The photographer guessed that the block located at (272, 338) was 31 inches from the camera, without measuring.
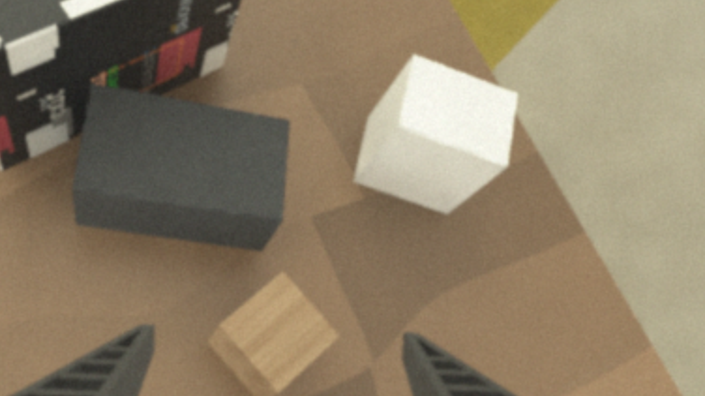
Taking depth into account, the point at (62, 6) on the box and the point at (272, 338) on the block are 5 inches apart.
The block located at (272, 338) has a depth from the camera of 9.5 inches.
